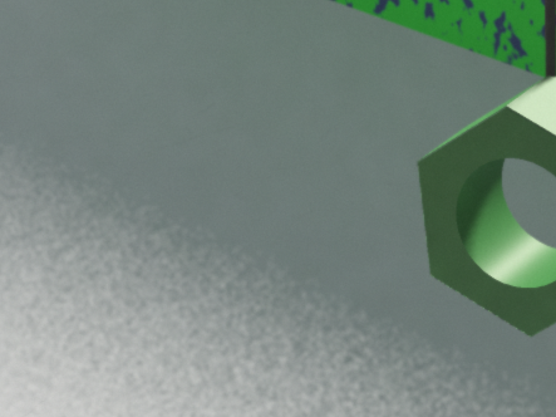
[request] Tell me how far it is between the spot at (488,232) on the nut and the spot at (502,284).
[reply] around 1.3 cm
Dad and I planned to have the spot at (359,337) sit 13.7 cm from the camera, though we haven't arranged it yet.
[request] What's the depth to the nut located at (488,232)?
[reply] around 58.3 cm
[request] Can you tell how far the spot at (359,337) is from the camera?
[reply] around 100.7 cm
